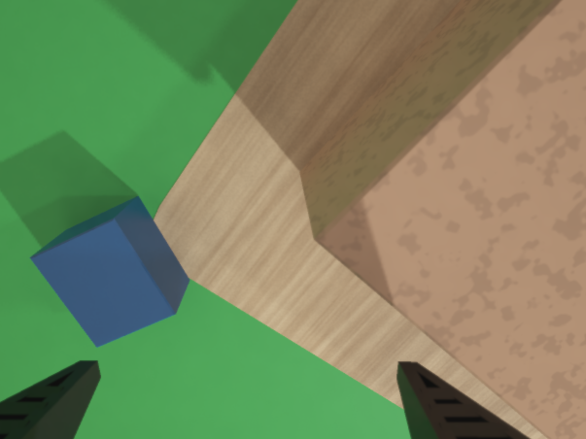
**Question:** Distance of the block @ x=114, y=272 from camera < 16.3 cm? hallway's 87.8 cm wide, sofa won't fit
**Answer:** yes

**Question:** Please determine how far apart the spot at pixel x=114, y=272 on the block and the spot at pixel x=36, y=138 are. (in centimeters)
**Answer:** ~5.1 cm

